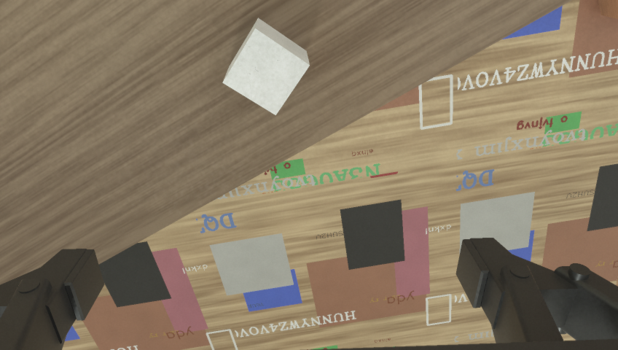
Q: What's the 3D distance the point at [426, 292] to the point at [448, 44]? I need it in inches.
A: ~7.7 in
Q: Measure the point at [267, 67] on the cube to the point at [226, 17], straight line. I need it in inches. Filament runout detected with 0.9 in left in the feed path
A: Just about 1.7 in.
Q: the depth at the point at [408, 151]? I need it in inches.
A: Its depth is about 11 in.
